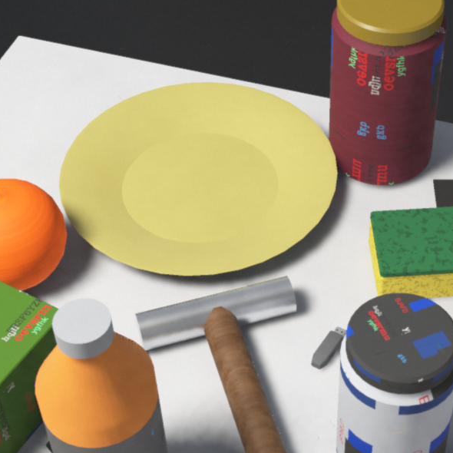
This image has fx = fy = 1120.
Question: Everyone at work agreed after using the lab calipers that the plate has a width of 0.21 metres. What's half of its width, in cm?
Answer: That comes to 10.5 cm.

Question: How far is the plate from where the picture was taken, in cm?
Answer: 87.6 cm.

